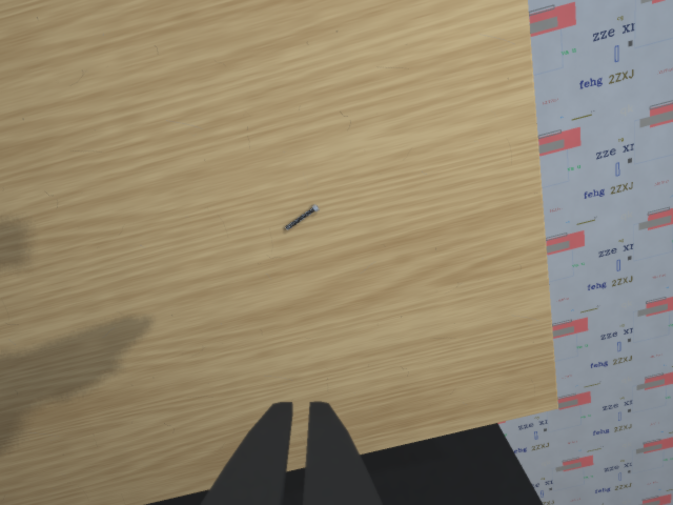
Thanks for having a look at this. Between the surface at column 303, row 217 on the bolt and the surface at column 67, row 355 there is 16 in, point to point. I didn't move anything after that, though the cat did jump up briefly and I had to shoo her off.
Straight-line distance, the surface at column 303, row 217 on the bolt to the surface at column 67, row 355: 16 in.
